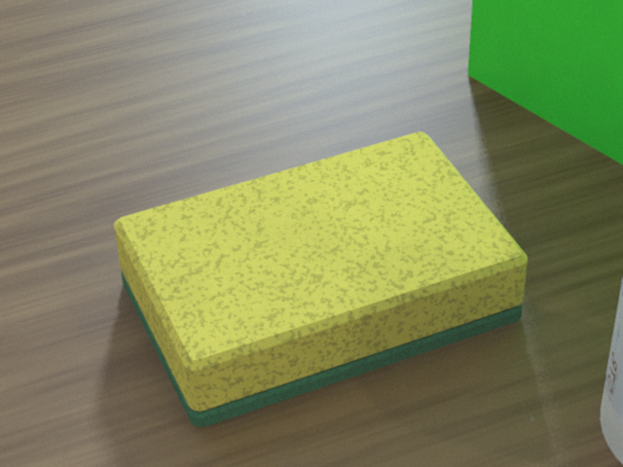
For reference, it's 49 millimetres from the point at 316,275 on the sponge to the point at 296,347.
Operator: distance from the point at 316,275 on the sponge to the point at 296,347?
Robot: 49 millimetres.
